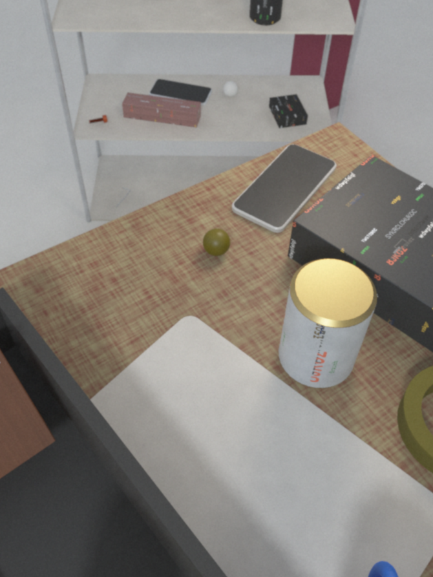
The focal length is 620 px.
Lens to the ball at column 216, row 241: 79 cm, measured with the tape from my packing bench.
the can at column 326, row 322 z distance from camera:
60 cm
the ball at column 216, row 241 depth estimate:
79 cm
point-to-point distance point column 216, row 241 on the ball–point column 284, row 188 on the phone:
16 cm
